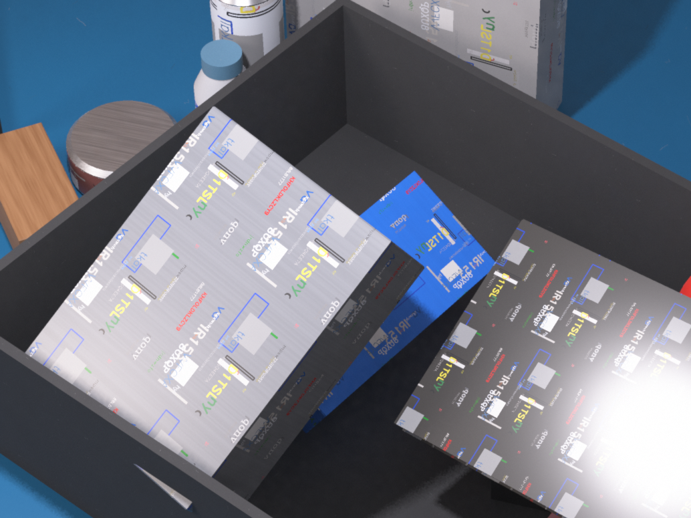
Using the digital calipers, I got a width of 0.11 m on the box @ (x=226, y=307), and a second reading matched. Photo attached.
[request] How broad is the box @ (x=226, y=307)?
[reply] 0.11 m
